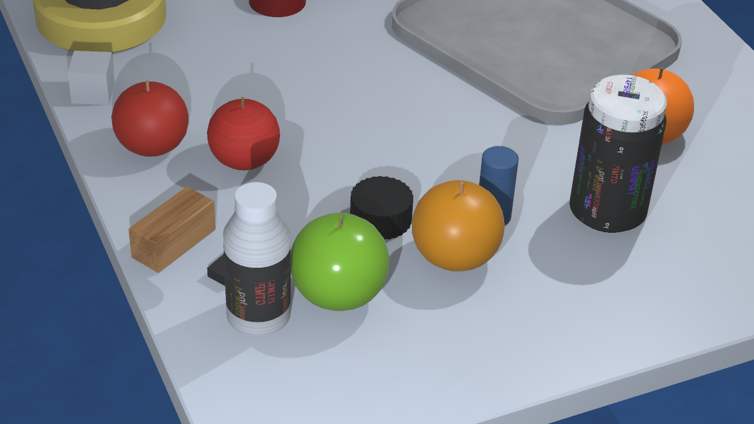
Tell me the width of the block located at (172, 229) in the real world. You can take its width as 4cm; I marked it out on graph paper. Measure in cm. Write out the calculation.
Actual span = 4.0 cm (as stated)
Answer: 4.0 cm
